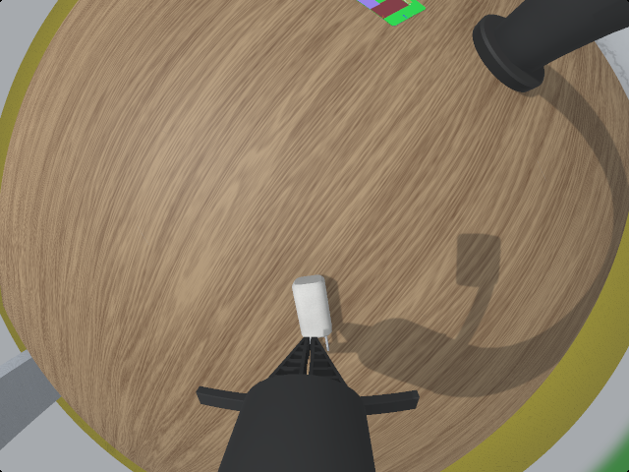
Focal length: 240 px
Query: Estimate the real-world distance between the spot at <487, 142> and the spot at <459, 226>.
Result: Around 8.3 centimetres.
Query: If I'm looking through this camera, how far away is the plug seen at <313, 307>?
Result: Roughly 17.2 centimetres from the viewpoint.
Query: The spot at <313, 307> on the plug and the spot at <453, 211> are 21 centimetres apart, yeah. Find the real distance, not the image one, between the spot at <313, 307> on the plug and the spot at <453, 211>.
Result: Based on your figure, 21 centimetres.
